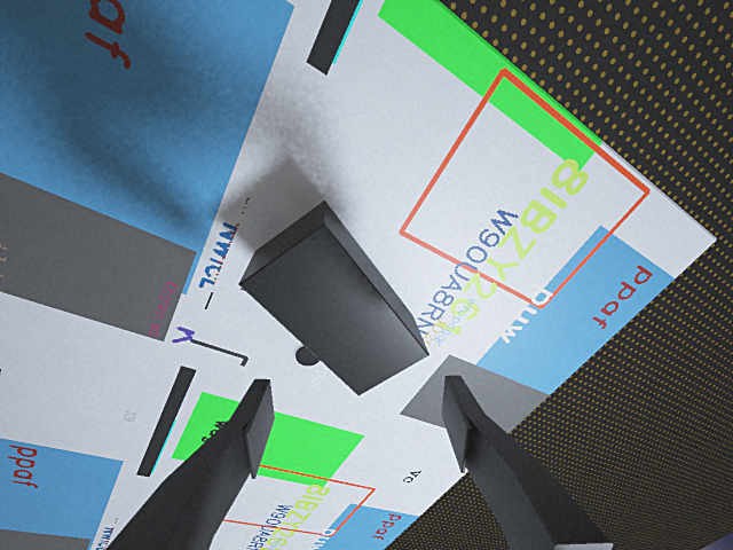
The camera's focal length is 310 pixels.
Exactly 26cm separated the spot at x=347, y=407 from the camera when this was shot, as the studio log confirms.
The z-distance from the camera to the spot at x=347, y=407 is 26cm.
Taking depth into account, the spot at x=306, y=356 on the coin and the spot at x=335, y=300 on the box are 8.6cm apart.
